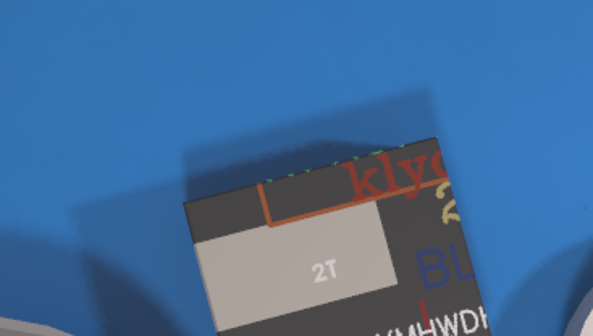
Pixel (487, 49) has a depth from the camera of 0.48 m.
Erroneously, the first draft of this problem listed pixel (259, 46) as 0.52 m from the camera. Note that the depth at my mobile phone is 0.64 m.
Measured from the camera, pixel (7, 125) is 0.47 m away.
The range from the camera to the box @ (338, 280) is 0.44 m.
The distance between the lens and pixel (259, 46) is 0.48 m.
